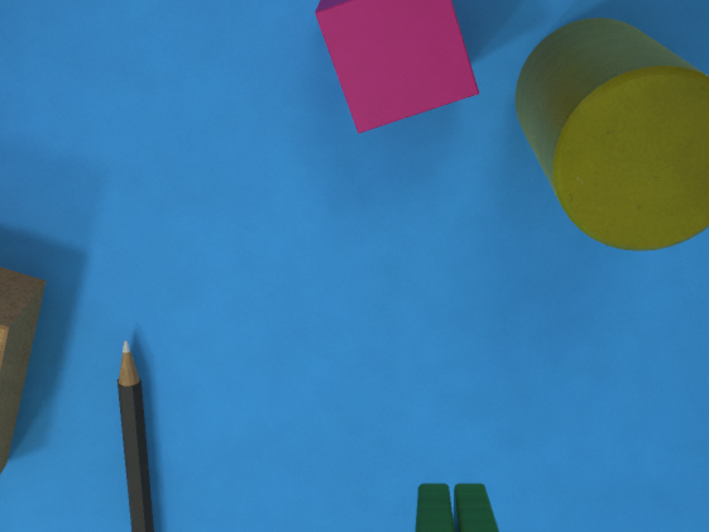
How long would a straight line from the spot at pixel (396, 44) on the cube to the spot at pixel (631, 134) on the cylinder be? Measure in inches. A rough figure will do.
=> roughly 2 inches
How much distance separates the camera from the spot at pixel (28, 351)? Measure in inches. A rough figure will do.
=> roughly 11 inches
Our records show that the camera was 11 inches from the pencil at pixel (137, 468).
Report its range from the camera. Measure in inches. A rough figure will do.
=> 11 inches
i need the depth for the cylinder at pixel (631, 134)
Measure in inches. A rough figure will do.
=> roughly 7 inches
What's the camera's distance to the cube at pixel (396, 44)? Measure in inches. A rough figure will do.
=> roughly 8 inches
